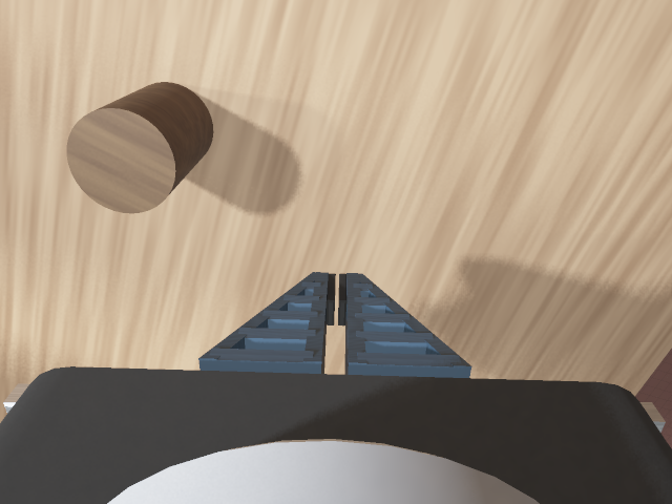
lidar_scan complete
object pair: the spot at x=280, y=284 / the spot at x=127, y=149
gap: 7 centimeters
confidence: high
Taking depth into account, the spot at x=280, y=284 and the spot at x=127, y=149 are 7 centimeters apart.
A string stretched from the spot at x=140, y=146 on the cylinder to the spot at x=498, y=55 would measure 9.3 centimeters.
